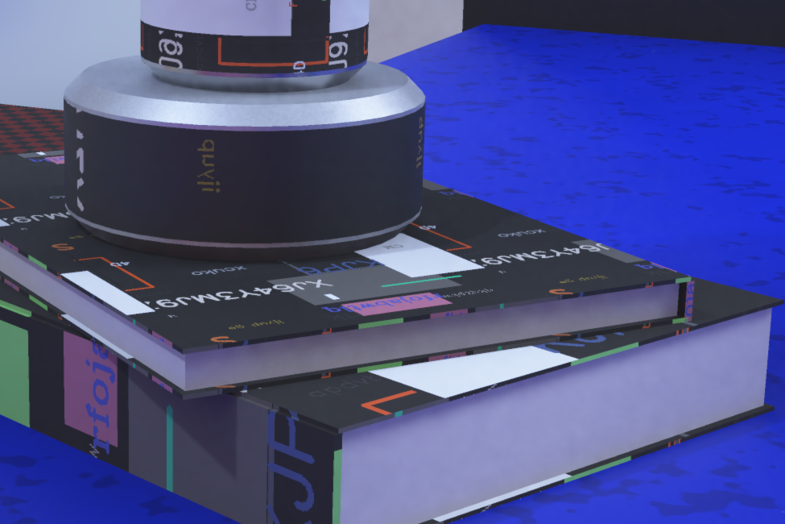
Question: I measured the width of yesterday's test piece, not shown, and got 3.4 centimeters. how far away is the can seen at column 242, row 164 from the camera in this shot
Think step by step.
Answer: True span ≈ 3.7 cm
Opposite edges: (240, 259), (244, 92)
Apparent span = sqrt((244 - 240)^2 + (259 - 92)^2) = 167 px
Focal length ≈ 2020 px
Distance from the camera = focal length * true span / apparent span = 2020 * 3.7 / 167 = 44.8 cm
